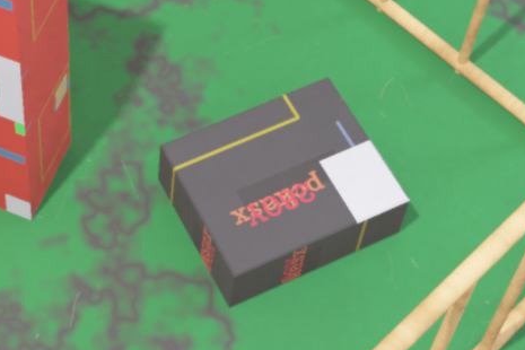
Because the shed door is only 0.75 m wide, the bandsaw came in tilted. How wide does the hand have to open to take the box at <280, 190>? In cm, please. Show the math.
Depth ≈ 61.4 cm
Edge pixels: (187, 230), (373, 147)
Span in pixels = sqrt((373 - 187)^2 + (230 - 147)^2) = 204 px
Focal length ≈ 1510 px
Actual span = depth * span in pixels / focal length = 61.4 * 204 / 1510 = 8.3 cm
